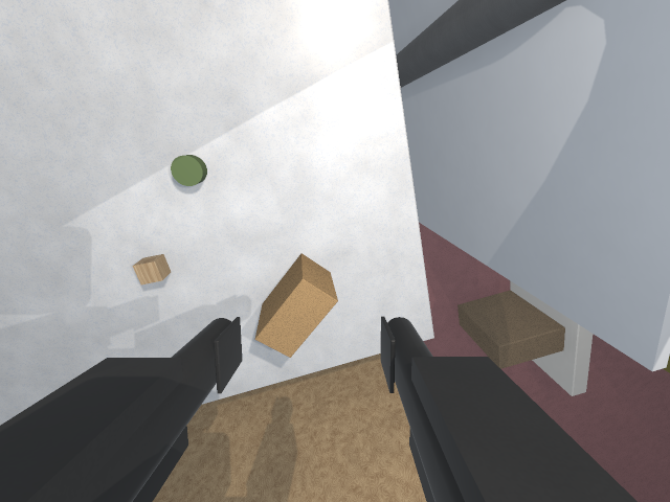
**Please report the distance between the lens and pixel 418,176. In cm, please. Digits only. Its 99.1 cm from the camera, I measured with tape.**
99.1

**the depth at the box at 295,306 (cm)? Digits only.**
35.7

